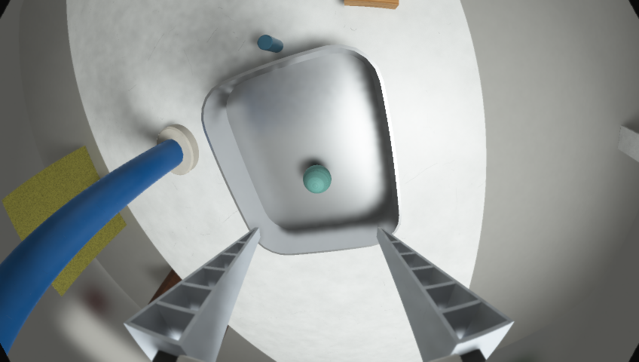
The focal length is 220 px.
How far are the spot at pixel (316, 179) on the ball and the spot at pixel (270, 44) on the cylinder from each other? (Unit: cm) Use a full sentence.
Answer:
Between the spot at pixel (316, 179) on the ball and the spot at pixel (270, 44) on the cylinder, the distance is 17.7 cm.
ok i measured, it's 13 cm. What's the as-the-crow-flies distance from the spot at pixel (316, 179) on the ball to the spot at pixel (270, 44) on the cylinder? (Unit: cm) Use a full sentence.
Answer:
Taking depth into account, the spot at pixel (316, 179) on the ball and the spot at pixel (270, 44) on the cylinder are 13 cm apart.
